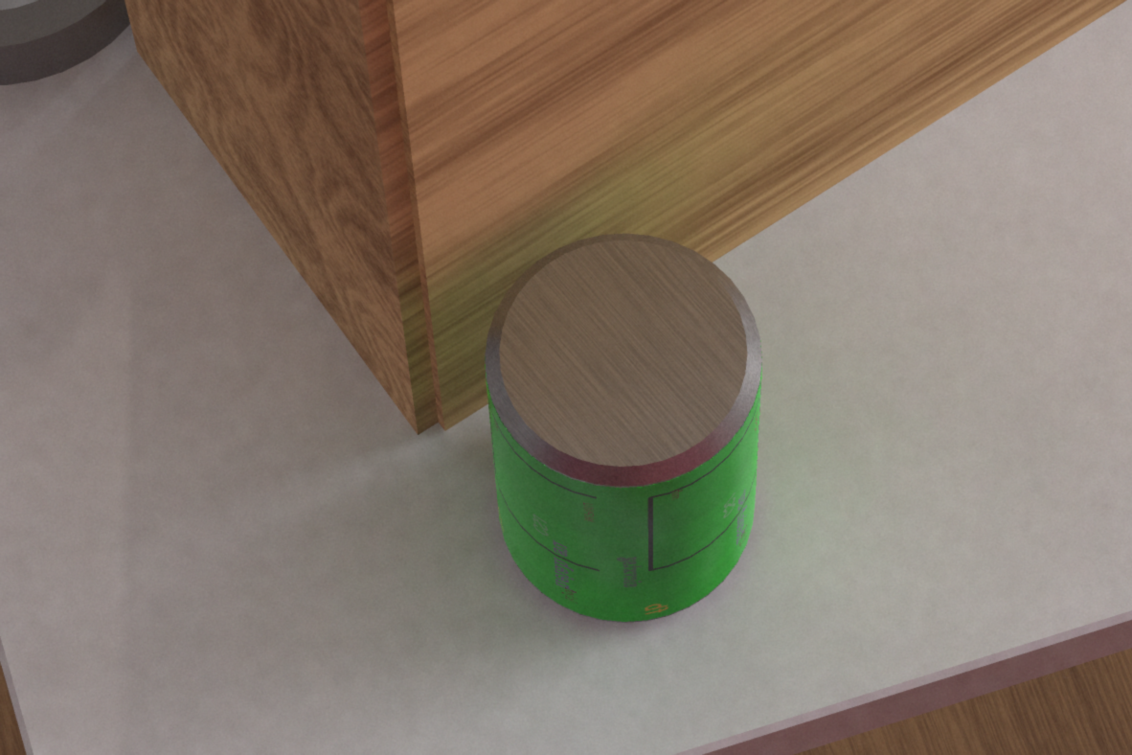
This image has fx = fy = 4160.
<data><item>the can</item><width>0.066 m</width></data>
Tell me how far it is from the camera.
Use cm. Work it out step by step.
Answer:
True size ≈ 6.6 cm, as given
Opposite edges: (491, 436), (759, 419)
Size in the image = √((759 - 491)² + (436 - 419)²) = 269 px
Distance = focal length · true size / size in the image = 4160 · 6.6 / 269 = 102.1 cm
